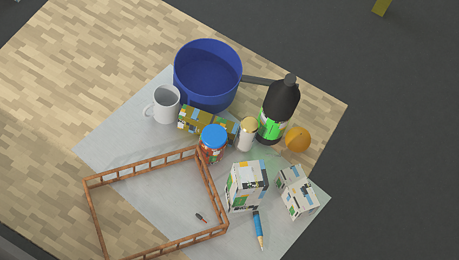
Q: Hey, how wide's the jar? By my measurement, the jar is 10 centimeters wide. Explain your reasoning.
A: True size ≈ 10.0 cm (given)
No estimate is needed, so the answer is 10.0 cm.
